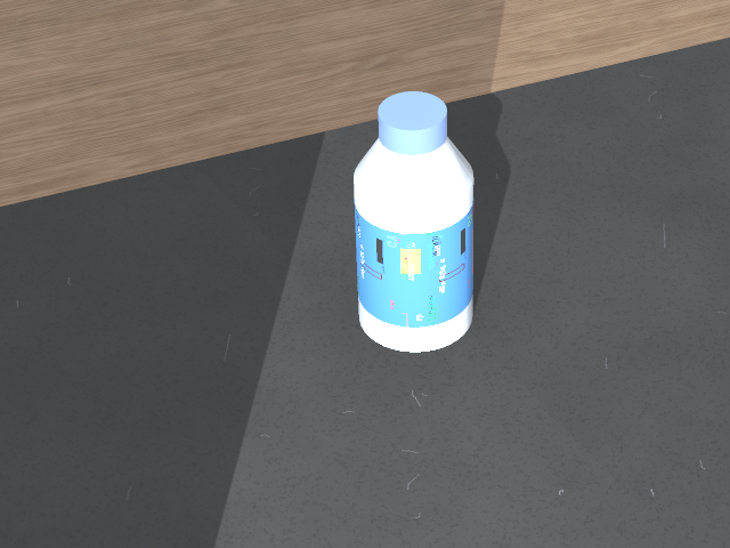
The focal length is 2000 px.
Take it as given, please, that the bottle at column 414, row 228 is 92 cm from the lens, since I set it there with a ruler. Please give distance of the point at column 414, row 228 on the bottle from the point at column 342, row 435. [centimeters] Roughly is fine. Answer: approximately 10 cm
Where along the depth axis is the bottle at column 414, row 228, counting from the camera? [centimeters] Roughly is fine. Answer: 92 cm
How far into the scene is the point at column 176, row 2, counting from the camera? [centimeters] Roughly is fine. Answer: approximately 259 cm
